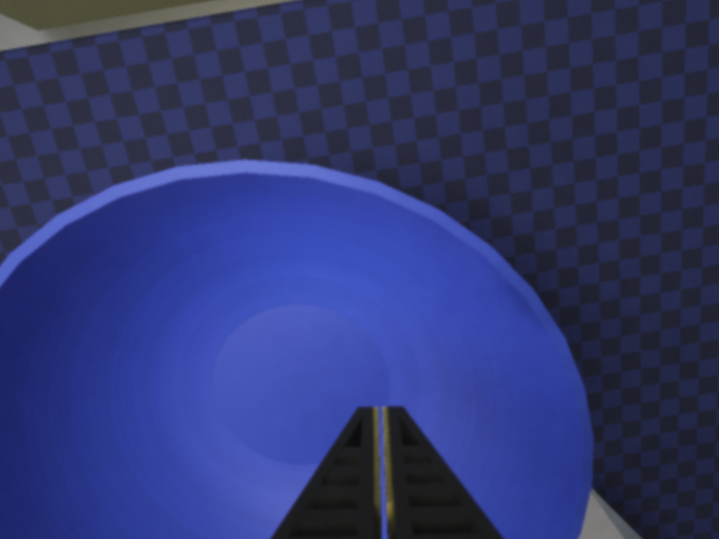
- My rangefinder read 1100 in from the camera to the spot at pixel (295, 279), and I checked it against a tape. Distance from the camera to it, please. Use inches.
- About 6.3 in, going by the photo. Is 1100 in a typo?
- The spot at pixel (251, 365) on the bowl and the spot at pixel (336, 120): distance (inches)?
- Just about 4.3 in.
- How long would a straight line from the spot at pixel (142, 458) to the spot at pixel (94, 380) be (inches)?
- 1.6 in
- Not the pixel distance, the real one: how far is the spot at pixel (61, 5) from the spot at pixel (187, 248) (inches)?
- It's about 38.4 in.
